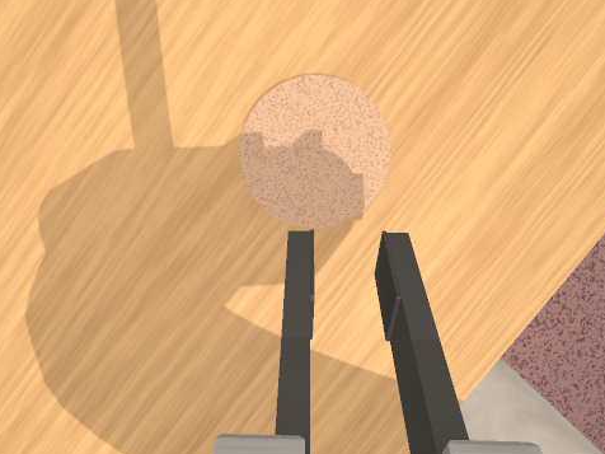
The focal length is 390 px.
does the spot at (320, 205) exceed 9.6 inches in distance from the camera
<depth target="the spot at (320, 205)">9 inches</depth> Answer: No.
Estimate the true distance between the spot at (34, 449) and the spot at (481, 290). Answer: Approximately 11.8 inches.
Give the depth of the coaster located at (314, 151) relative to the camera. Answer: Approximately 8.7 inches.
